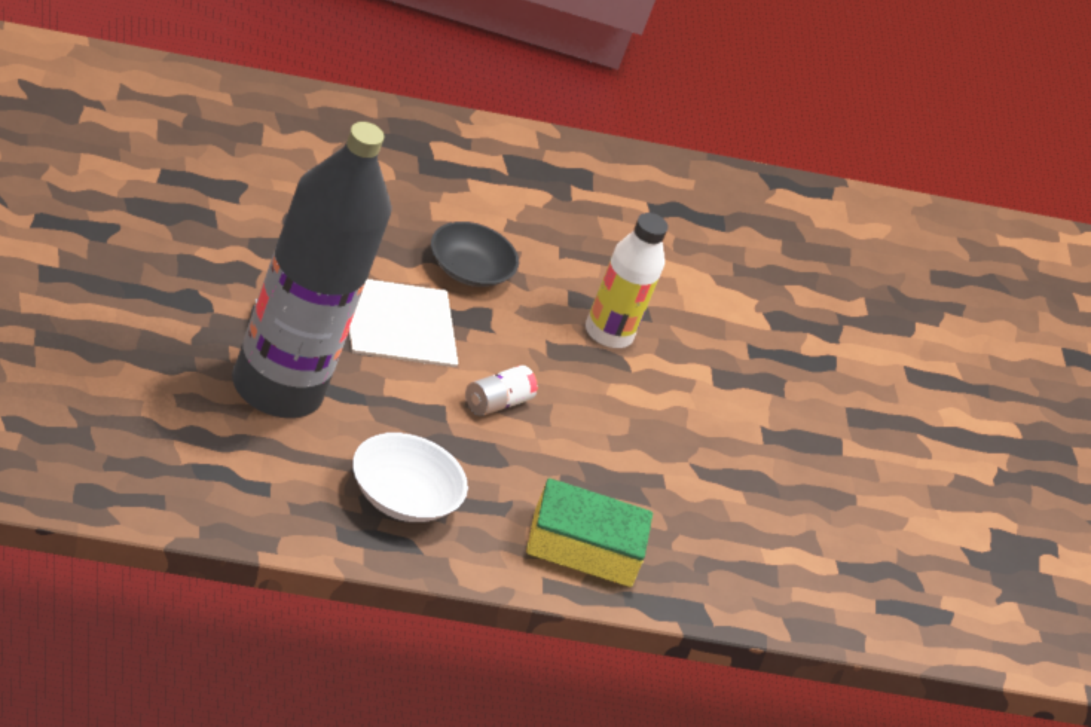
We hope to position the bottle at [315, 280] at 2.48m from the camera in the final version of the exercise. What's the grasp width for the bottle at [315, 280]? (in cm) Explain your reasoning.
Distance from the camera ~ 487.2 cm
Endpoints: (274, 252), (365, 285)
Span in the image = sqrt((365 - 274)**2 + (285 - 252)**2) = 97 px
Focal length ~ 5410 px
Real span = distance from the camera * span in the image / focal length = 487.2 * 97 / 5410 = 8.7 cm
